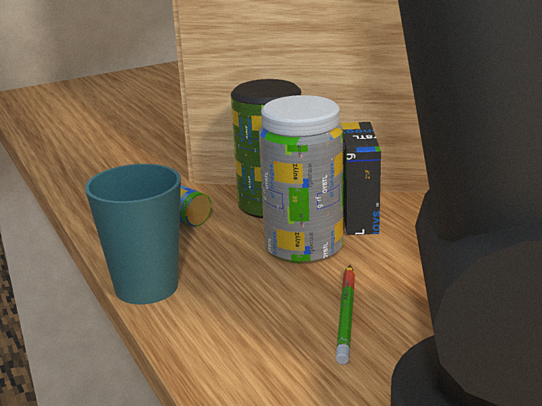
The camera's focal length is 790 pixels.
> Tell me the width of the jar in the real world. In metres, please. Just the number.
0.067
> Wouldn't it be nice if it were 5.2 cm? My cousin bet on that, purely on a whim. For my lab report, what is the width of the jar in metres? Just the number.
0.067
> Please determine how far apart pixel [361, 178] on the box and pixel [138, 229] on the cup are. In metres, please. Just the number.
0.212
